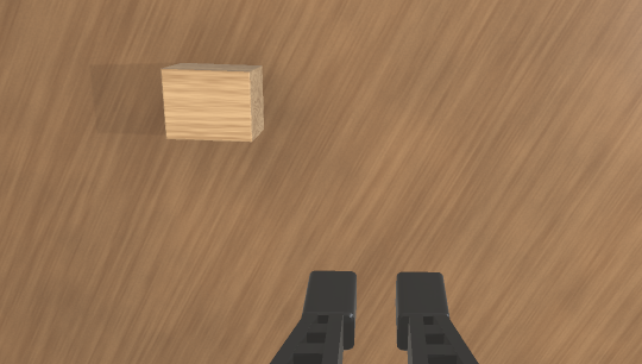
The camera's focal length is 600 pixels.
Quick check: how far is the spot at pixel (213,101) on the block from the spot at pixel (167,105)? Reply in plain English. Straight line: 1.8 cm.
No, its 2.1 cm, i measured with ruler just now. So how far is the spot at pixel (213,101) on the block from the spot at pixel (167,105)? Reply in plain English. It comes to 2.1 cm.
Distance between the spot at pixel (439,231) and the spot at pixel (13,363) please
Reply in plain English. 25.5 cm
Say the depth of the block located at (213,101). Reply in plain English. Depth: 28 cm.
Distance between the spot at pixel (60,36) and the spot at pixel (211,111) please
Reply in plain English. Straight line: 9 cm.
